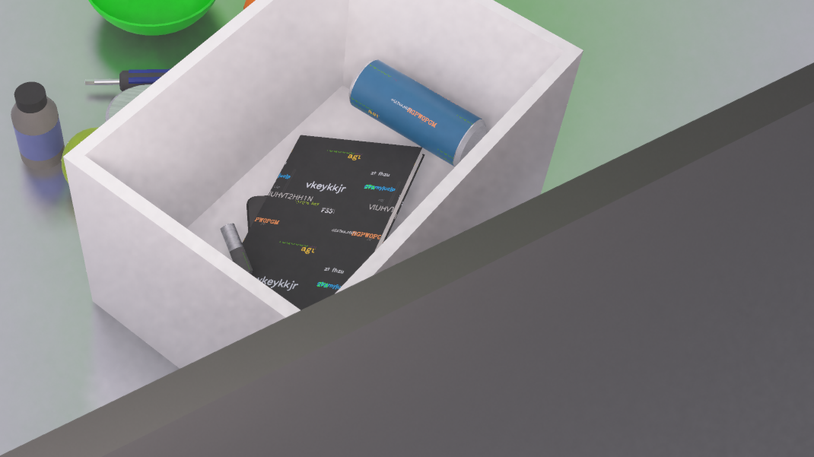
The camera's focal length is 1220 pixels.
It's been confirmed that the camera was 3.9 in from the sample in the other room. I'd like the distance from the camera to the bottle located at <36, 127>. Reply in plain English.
47.2 in, roughly.

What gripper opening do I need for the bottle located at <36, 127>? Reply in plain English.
1.7 in

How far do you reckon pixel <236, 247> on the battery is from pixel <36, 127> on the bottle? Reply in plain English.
My estimate is 9.3 in.

